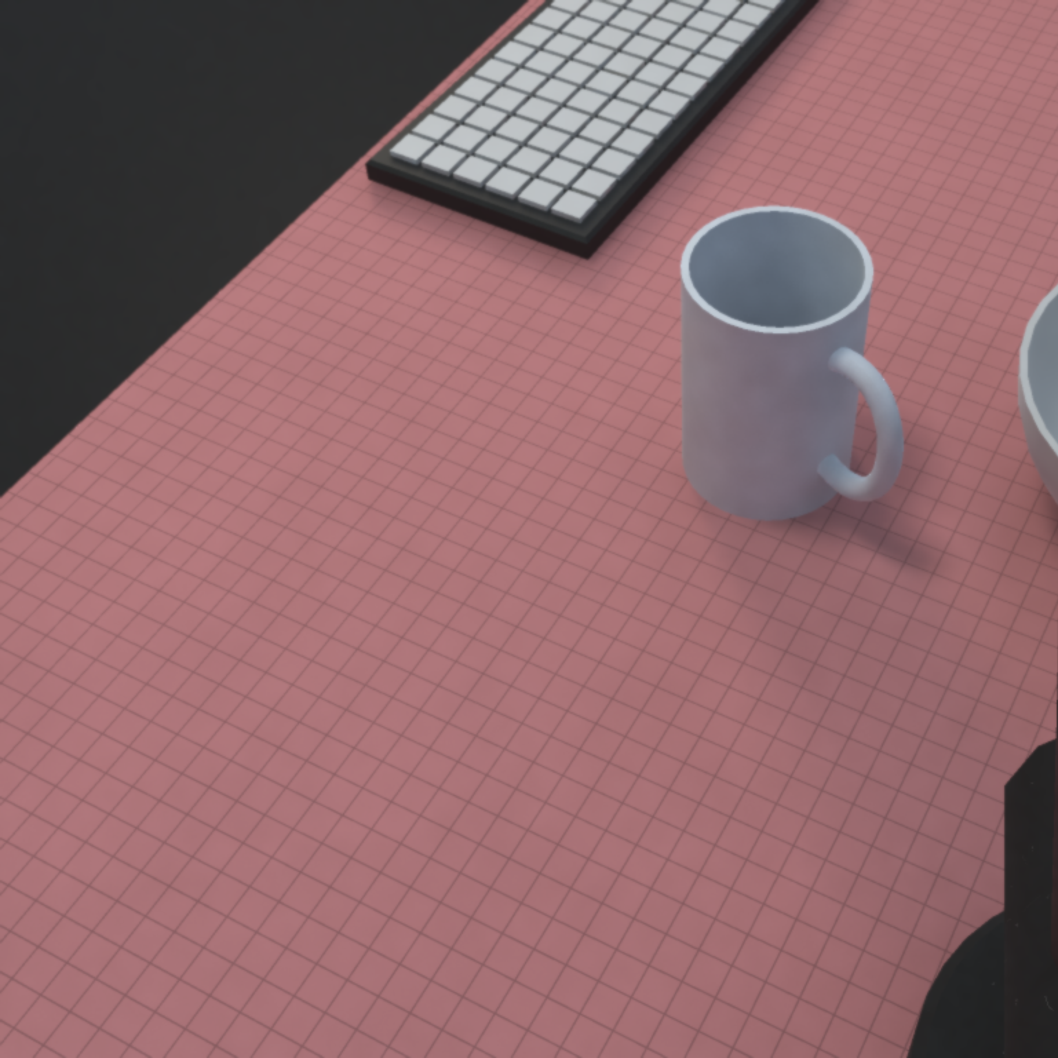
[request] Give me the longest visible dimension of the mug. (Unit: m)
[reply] 0.125
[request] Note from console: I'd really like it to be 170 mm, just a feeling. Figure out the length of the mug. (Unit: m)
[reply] 0.125
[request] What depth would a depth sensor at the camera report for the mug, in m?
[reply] 0.556
